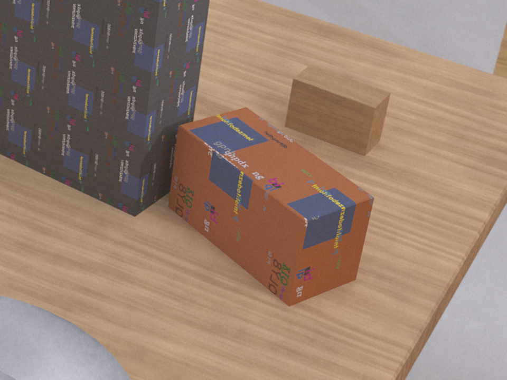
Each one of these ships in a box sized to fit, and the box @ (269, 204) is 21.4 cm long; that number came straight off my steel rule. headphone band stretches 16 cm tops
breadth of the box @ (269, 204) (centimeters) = 12.6
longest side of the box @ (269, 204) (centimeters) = 21.4
